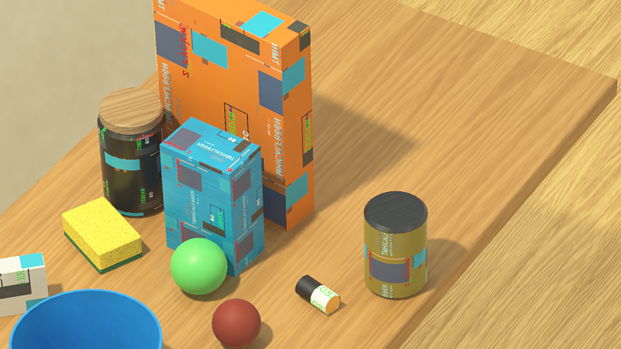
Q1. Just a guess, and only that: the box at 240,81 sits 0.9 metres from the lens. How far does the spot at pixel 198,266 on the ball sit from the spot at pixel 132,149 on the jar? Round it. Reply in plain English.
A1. I'd say 0.2 metres.

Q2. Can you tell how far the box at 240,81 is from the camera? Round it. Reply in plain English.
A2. 3.1 metres from the camera.

